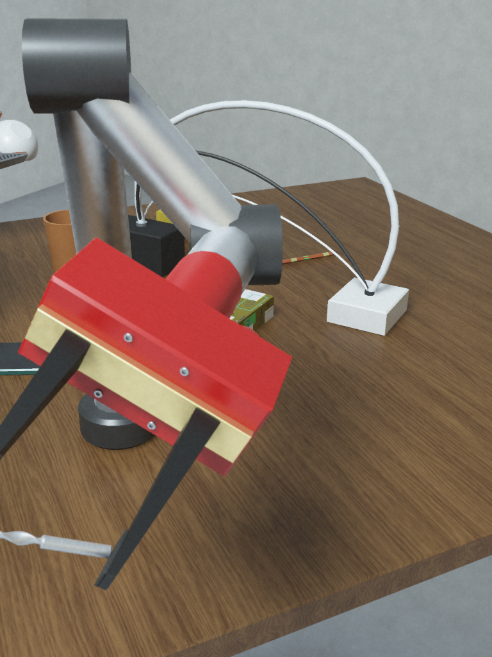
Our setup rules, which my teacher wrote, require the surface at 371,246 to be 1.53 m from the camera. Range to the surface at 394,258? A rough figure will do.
Around 1.23 m.

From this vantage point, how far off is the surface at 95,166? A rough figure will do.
The camera is 0.56 m from the surface at 95,166.

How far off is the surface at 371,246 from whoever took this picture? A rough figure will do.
Depth: 1.28 m.

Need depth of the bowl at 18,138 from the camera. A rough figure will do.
Roughly 1.21 m.

